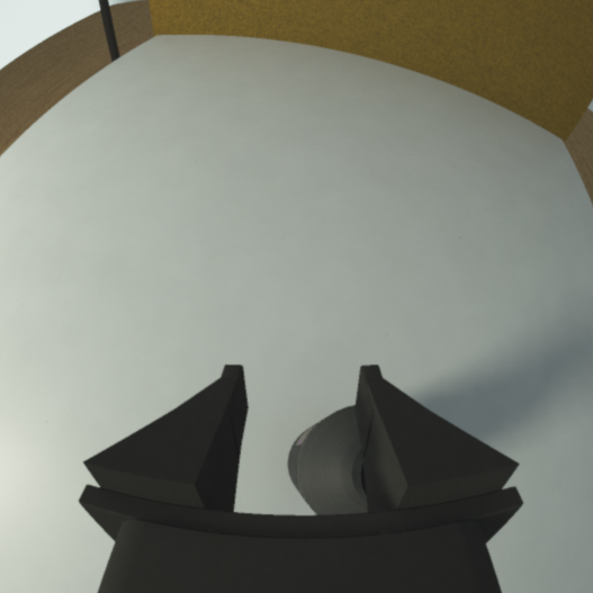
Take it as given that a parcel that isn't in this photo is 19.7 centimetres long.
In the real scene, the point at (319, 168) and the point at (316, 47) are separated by 45.3 centimetres, point to point.
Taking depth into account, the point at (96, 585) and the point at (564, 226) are 71.7 centimetres apart.
